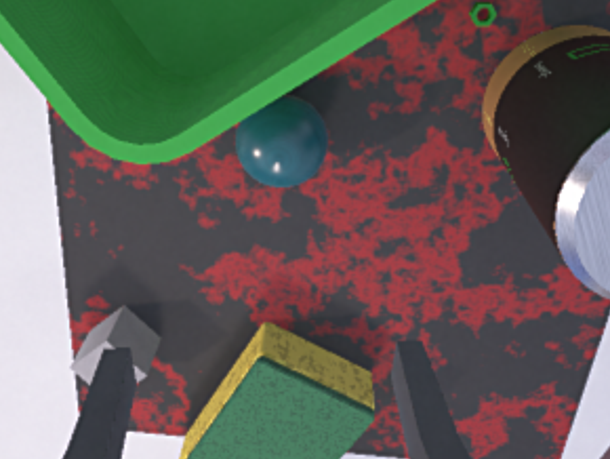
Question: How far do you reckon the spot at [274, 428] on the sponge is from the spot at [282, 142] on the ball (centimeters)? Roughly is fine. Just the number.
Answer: 17

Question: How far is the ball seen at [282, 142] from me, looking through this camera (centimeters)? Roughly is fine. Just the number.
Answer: 25

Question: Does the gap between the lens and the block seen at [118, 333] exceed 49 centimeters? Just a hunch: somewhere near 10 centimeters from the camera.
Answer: Nope

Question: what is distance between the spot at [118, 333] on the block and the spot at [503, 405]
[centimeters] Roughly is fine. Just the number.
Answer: 23

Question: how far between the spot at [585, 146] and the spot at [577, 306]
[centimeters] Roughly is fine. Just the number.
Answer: 18

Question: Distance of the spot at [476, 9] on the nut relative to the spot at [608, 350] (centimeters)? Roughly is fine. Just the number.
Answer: 21

